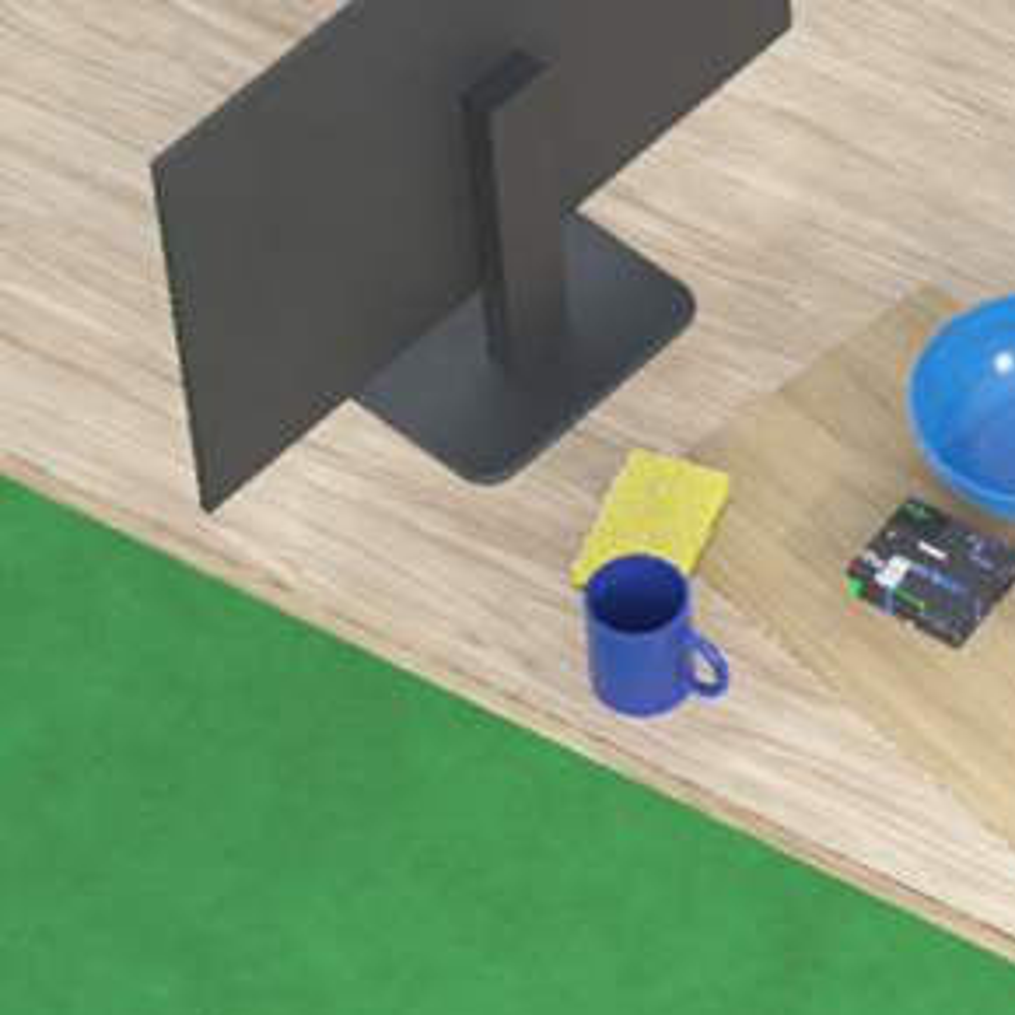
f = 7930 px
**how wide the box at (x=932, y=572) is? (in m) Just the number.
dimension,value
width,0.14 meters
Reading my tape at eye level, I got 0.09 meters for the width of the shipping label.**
0.14

